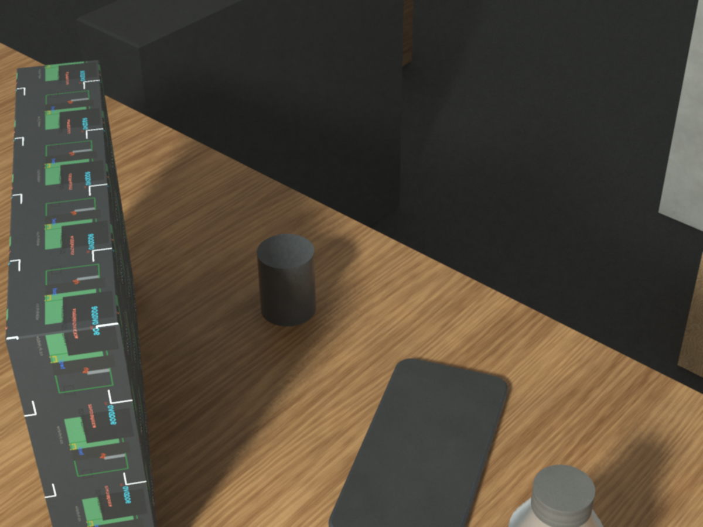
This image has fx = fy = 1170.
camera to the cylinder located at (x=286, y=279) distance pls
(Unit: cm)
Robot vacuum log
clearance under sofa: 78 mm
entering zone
80.8 cm

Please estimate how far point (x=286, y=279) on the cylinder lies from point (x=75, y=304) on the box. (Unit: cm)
25.8 cm

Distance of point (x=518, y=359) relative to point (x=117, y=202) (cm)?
29.1 cm

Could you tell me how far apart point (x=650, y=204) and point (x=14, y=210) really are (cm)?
211.6 cm

